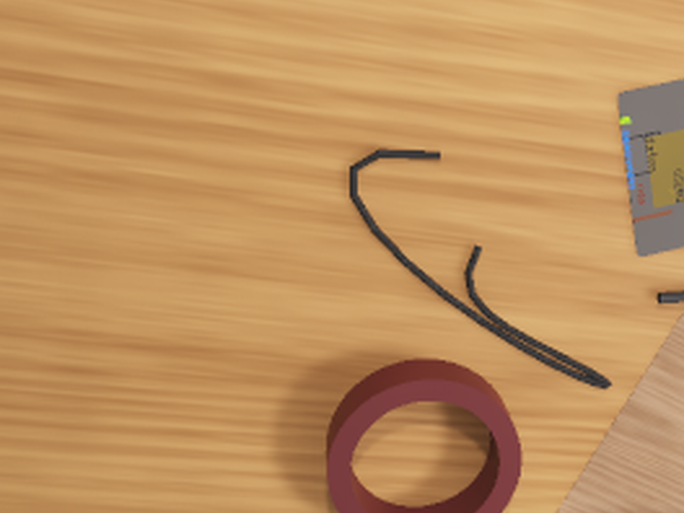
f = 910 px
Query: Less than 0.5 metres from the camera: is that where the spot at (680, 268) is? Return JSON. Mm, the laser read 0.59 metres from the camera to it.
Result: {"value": false}
